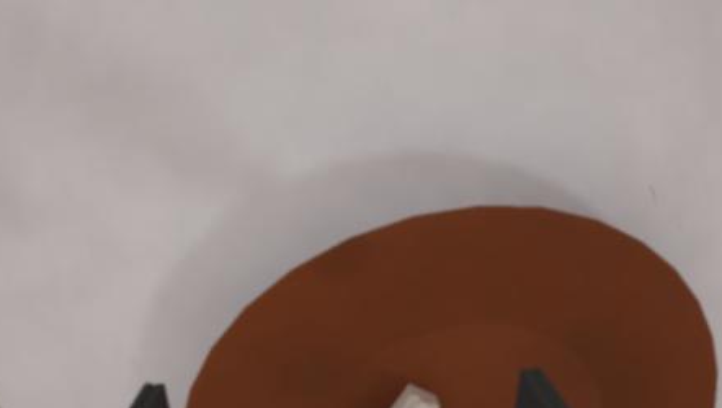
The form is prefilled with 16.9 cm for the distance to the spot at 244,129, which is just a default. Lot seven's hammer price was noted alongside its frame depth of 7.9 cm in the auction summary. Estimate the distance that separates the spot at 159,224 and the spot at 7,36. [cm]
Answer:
8.8
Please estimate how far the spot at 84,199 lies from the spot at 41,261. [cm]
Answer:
3.2
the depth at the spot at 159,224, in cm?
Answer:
15.8
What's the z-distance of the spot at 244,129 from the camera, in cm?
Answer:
15.2
